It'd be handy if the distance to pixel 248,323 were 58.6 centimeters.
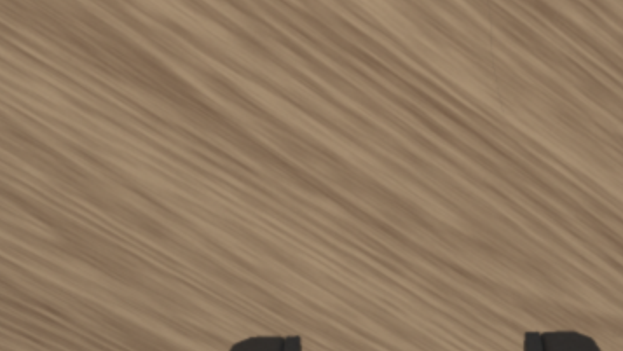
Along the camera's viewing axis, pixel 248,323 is 49.8 centimeters out.
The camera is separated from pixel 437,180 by 45.4 centimeters.
